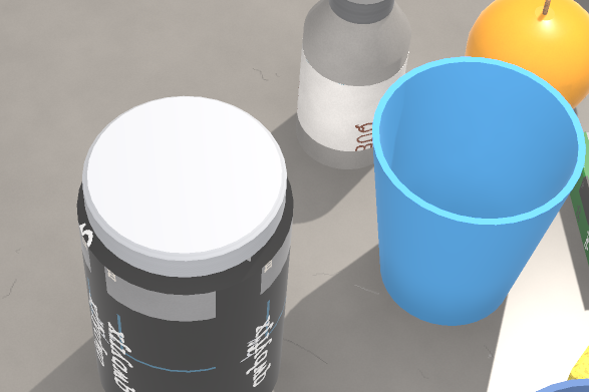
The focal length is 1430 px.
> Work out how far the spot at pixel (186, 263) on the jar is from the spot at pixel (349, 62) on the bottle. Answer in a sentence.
I'd say 178mm.
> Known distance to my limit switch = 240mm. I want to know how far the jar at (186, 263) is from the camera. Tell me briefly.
512mm.
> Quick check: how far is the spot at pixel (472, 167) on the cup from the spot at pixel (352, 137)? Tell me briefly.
Looks like 62mm.
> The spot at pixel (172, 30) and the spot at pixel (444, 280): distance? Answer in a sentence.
It's about 229mm.
